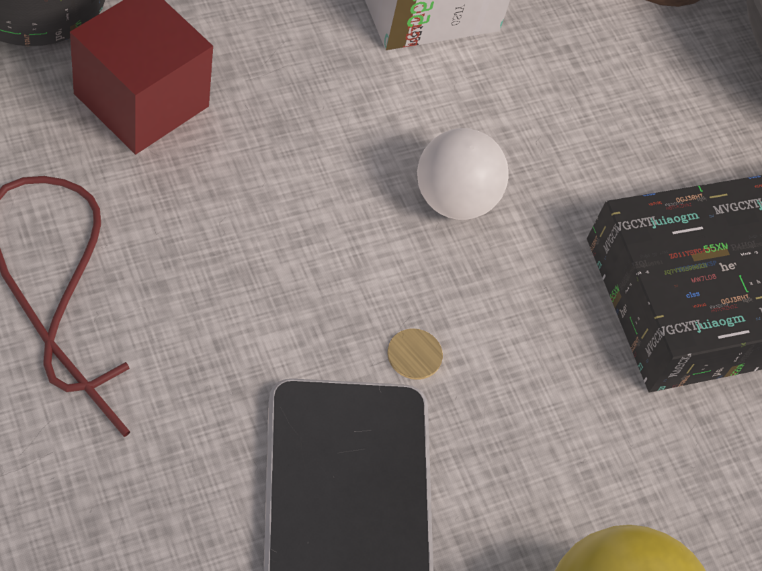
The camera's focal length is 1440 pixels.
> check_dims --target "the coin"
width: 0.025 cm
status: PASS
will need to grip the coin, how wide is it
That 0.025 cm doesn't fit this picture. I'd estimate 0.025 metres.
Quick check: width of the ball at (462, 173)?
0.042 metres
